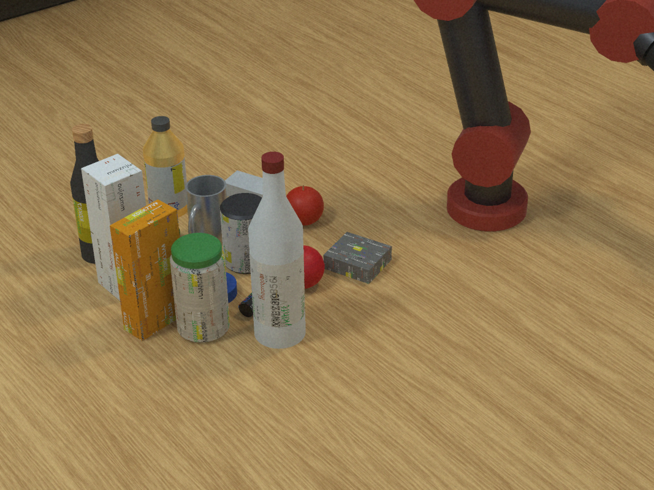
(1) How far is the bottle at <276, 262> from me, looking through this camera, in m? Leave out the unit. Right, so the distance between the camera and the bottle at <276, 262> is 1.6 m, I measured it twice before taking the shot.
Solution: 1.6
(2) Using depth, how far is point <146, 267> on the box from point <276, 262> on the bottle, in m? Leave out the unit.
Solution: 0.19
